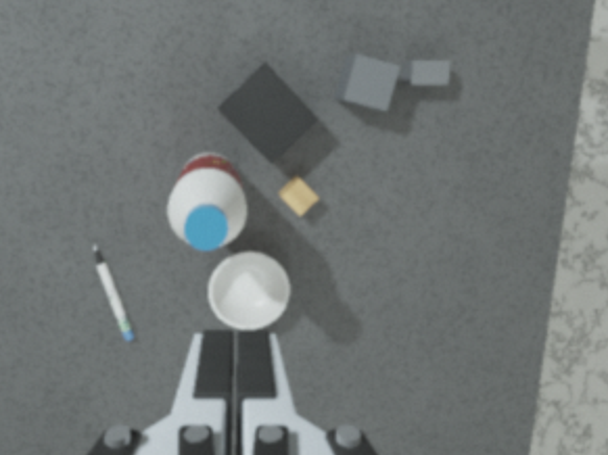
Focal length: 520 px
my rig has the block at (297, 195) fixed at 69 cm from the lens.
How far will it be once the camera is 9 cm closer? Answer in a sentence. It works out to 60 cm.
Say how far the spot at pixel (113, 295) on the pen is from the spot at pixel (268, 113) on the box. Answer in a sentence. The straight-line distance between the spot at pixel (113, 295) on the pen and the spot at pixel (268, 113) on the box is 33 cm.
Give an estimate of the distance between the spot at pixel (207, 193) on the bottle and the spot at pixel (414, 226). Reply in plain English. Straight-line distance, the spot at pixel (207, 193) on the bottle to the spot at pixel (414, 226): 36 cm.
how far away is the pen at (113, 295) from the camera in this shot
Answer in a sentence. Seen from the camera, the pen at (113, 295) lies at a depth of 70 cm.
